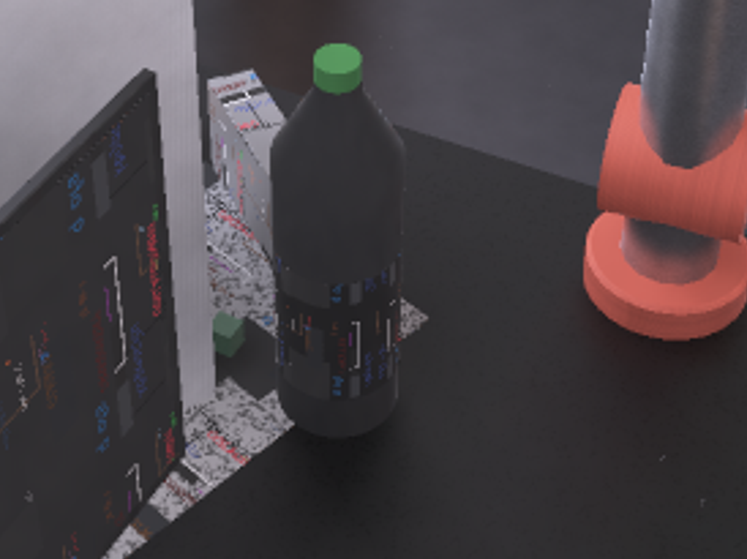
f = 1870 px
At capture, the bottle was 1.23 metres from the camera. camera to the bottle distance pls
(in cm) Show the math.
Distance from the camera: about 123.0 cm (your figure)
Answer: 123.0 cm
